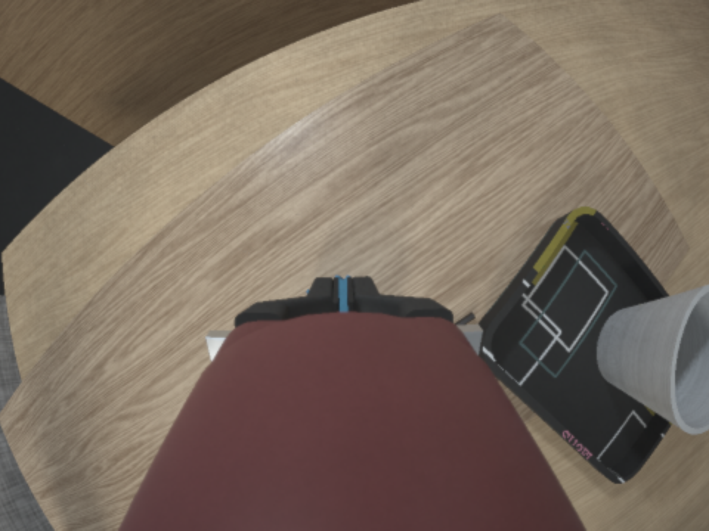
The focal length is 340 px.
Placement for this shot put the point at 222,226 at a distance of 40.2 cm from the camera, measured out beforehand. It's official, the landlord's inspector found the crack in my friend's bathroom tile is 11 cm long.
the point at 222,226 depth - 40.2 cm
